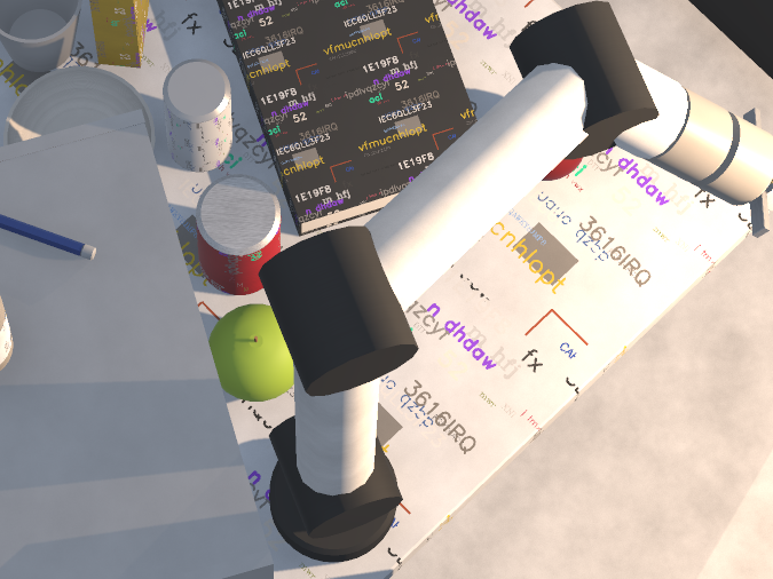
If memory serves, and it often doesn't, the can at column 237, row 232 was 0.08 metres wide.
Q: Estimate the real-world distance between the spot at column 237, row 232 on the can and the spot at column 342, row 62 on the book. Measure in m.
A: ~0.21 metres
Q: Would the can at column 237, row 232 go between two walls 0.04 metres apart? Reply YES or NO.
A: NO
